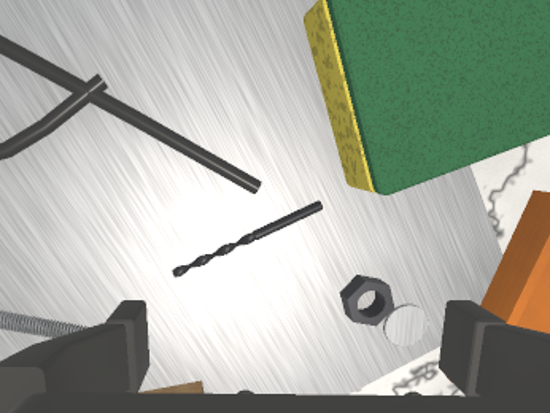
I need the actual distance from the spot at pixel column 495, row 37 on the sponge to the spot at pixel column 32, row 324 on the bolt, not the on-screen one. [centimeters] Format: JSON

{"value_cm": 19.7}

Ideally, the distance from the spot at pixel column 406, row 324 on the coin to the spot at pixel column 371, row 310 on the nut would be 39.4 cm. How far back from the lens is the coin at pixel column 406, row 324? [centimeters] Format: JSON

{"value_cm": 20.5}

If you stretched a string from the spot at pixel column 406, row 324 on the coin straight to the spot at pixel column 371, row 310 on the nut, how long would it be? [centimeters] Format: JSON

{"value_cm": 2.1}

